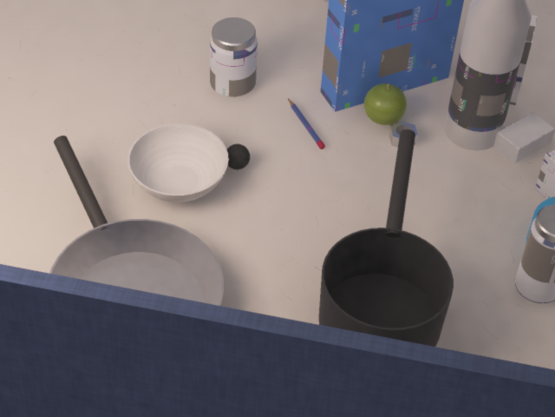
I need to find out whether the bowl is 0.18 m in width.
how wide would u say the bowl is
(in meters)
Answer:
0.15 m
